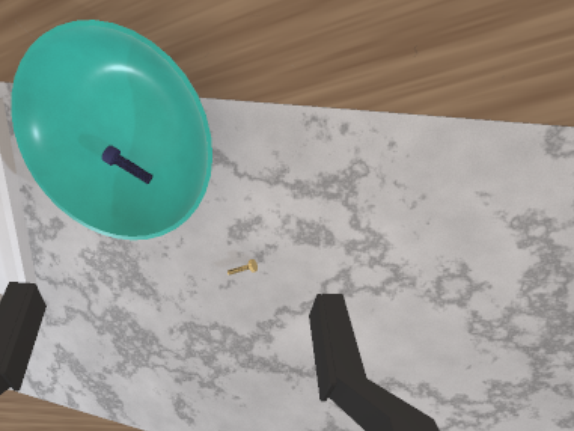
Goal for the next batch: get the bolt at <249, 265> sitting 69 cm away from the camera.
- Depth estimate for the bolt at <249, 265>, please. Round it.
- The distance between the lens and the bolt at <249, 265> is 32 cm.
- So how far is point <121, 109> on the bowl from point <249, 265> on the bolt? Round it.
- From point <121, 109> on the bowl to point <249, 265> on the bolt it is 14 cm.
